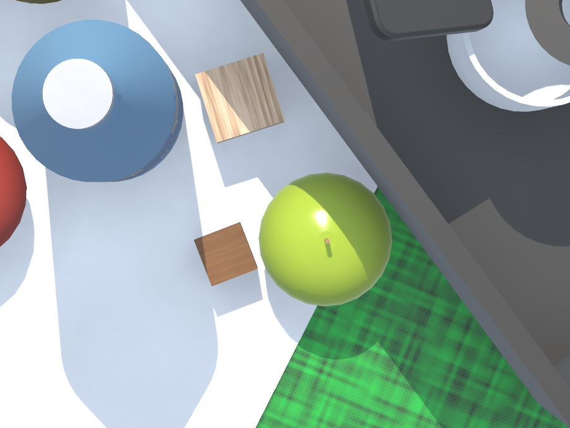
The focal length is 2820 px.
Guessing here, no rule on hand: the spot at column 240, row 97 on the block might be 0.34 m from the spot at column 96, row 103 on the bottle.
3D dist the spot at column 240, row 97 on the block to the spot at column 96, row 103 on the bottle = 0.27 m.
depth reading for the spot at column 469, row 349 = 1.51 m.
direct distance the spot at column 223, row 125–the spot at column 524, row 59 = 0.17 m.
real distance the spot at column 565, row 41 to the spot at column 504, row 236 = 0.16 m.
